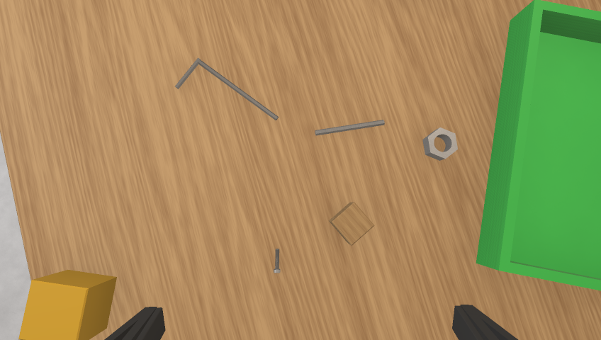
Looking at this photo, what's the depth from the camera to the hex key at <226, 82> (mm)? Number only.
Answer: 247
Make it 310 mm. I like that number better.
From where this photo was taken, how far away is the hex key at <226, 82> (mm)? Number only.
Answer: 247
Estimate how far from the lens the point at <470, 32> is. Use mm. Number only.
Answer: 257
